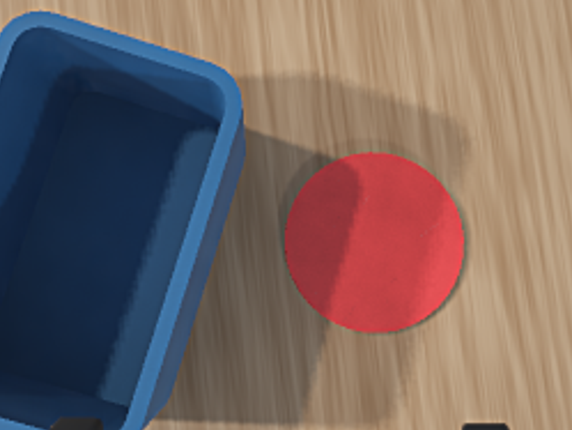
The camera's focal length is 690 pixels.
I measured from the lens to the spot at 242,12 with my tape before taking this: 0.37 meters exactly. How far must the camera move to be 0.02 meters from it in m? 0.35
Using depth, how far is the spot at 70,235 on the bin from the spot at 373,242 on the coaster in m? 0.152
